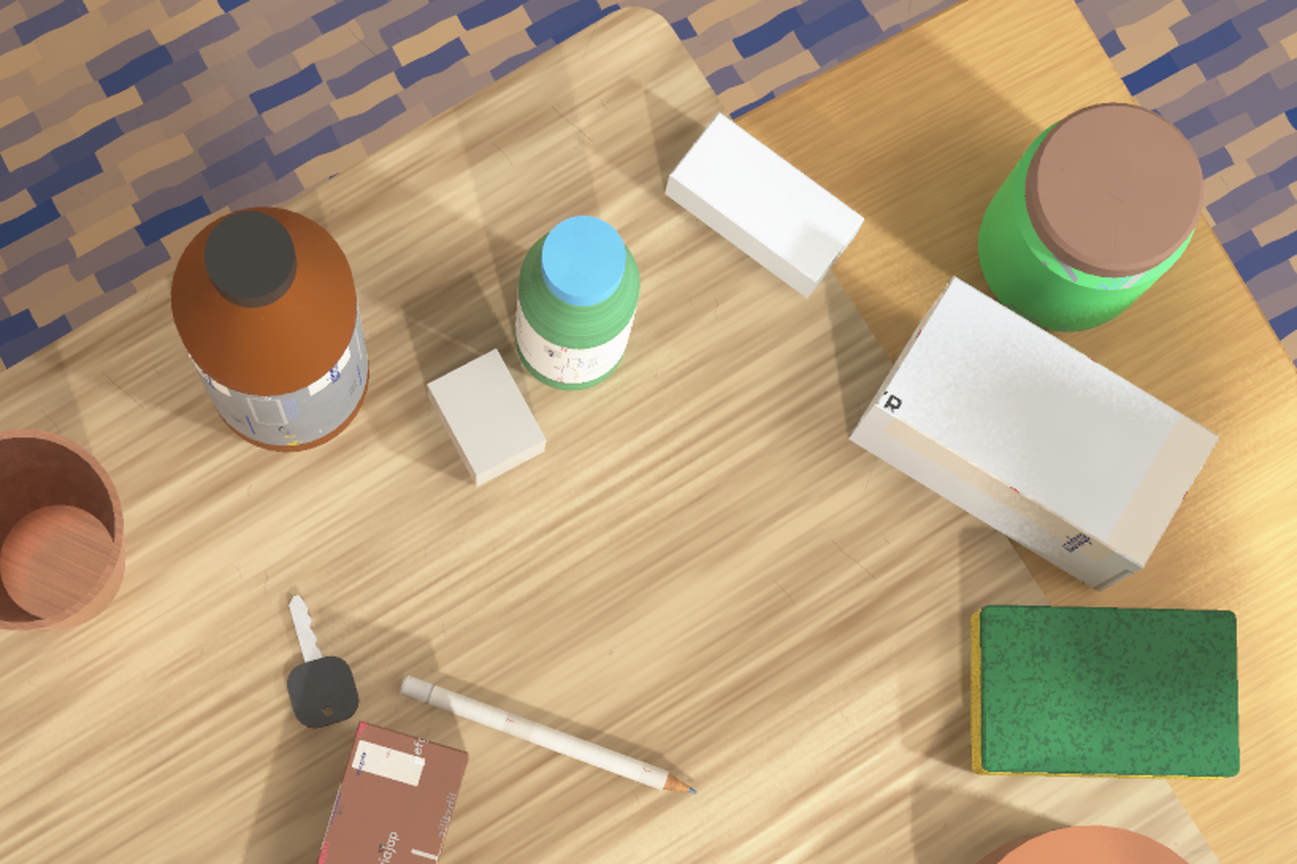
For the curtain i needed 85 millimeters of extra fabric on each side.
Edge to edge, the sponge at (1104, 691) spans 66 millimeters.
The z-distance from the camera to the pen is 1010 millimeters.
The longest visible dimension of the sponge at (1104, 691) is 103 millimeters.
